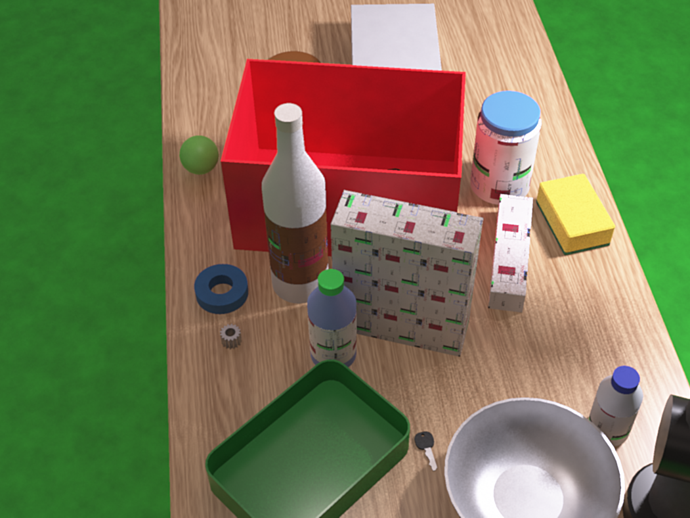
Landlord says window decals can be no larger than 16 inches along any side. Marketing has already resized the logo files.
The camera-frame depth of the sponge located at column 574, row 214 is 55 inches.
